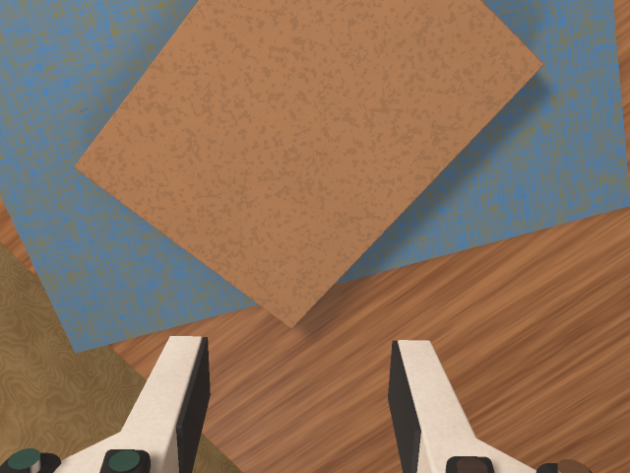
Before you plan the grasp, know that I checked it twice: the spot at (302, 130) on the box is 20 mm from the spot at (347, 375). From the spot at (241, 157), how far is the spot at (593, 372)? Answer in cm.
Straight line: 32 cm.
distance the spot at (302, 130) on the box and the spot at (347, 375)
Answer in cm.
Roughly 20 cm. The 20 mm figure must have the wrong number or unit.
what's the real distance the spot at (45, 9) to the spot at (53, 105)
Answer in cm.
I'd say 5.7 cm.
